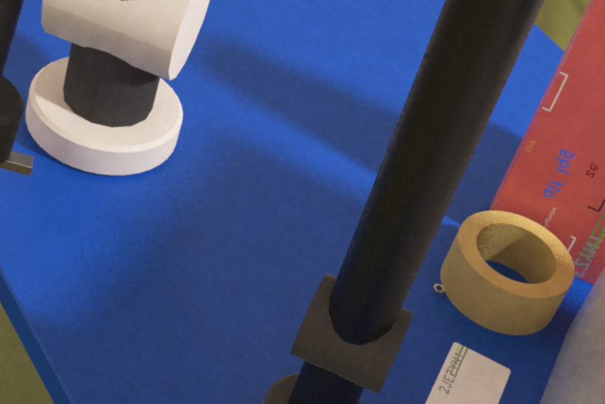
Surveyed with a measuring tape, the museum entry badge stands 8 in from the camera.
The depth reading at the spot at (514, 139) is 54 in.
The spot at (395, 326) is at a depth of 35 in.
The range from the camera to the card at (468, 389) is 43 in.
